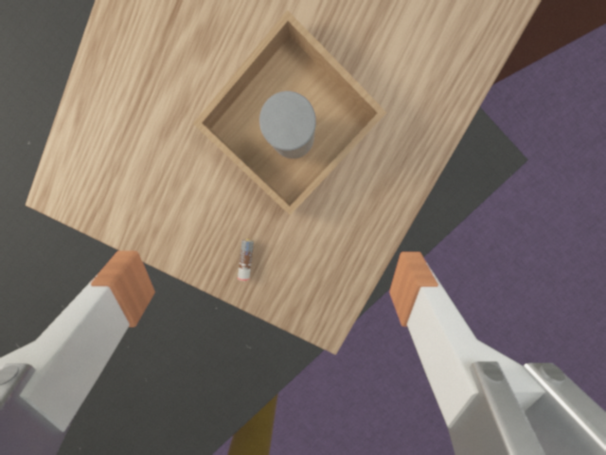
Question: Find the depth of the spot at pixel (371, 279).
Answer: around 34.4 cm

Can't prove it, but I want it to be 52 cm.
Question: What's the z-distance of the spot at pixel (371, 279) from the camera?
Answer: around 34.4 cm

